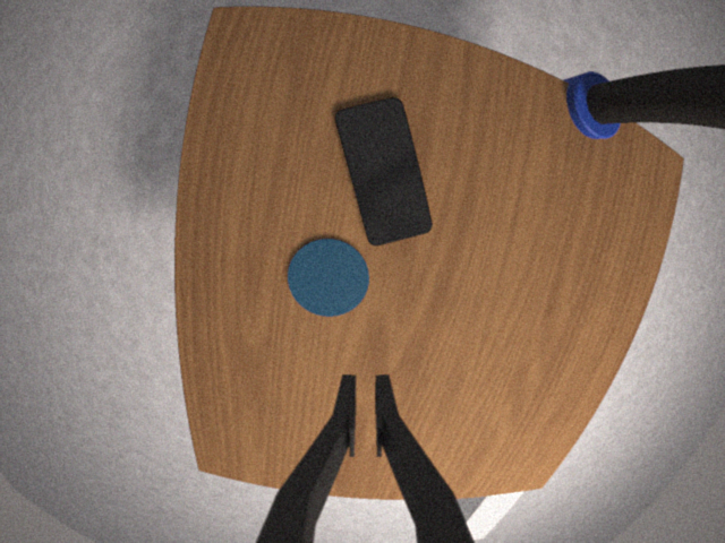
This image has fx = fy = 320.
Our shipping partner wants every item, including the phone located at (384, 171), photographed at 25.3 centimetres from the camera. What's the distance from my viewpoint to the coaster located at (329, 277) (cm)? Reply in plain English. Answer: Roughly 36.7 cm.
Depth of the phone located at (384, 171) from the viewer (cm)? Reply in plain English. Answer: Its depth is about 32.9 cm.
